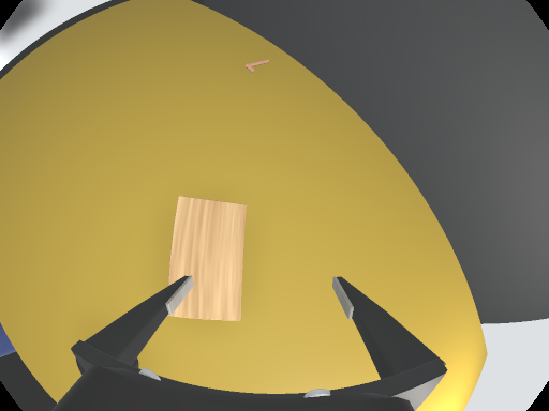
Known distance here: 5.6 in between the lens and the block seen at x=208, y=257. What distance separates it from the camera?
It's 5.6 in away.
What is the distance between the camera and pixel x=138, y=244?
6.1 in.
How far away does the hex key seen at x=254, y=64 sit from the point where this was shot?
10.5 in.
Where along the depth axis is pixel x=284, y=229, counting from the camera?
8.2 in from the camera.
